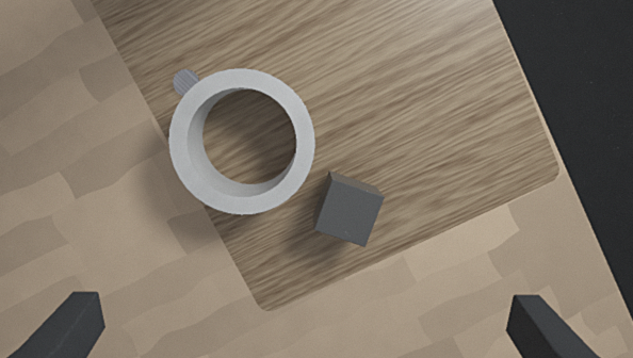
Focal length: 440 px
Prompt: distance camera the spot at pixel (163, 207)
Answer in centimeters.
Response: The depth of the spot at pixel (163, 207) is 35.9 cm.

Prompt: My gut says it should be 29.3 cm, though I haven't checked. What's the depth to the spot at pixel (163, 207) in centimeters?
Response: The range from the camera to the spot at pixel (163, 207) is 35.9 cm.

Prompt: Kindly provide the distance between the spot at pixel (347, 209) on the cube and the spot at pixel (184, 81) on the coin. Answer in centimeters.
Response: A straight line from the spot at pixel (347, 209) on the cube to the spot at pixel (184, 81) on the coin would be 15.9 cm long.

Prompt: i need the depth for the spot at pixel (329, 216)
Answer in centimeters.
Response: The distance from the camera to the spot at pixel (329, 216) is 32.2 cm.

